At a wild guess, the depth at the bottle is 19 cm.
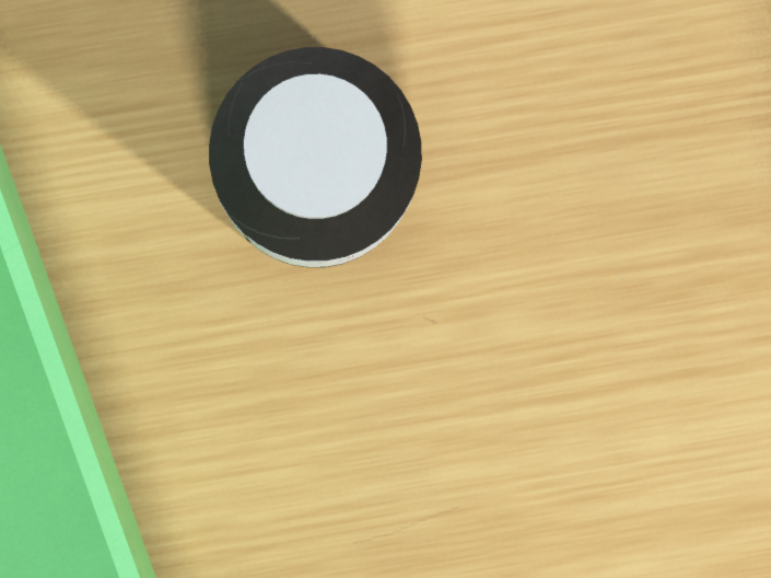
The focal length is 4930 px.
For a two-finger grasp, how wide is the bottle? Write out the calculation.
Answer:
Distance from the camera ~ 106.9 cm
Endpoints: (226, 210), (407, 101)
Apparent size = sqrt((407 - 226)**2 + (210 - 101)**2) = 211 px
Physical size = distance from the camera * apparent size / focal length = 106.9 * 211 / 4930 = 4.6 cm
